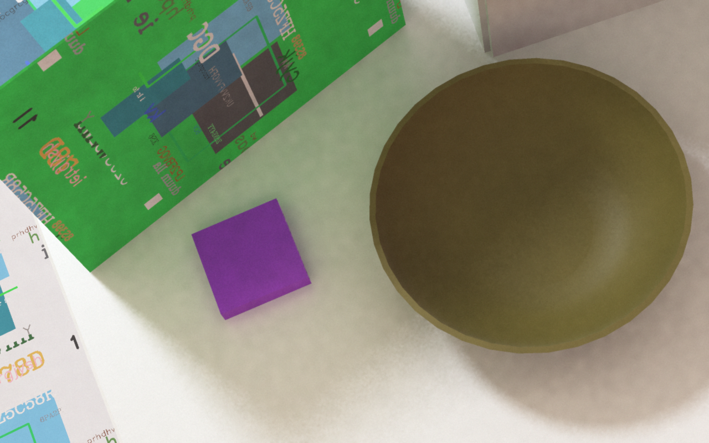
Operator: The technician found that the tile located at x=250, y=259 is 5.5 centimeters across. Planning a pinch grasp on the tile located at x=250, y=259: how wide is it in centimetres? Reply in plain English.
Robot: Width-wise, the tile located at x=250, y=259 comes in at 5.5 centimeters.
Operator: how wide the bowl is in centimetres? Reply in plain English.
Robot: The width across the bowl works out to 17.5 centimeters.
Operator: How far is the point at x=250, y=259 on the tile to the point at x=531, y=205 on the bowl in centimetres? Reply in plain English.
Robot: The Euclidean distance from the point at x=250, y=259 on the tile to the point at x=531, y=205 on the bowl measures 16.7 centimeters.
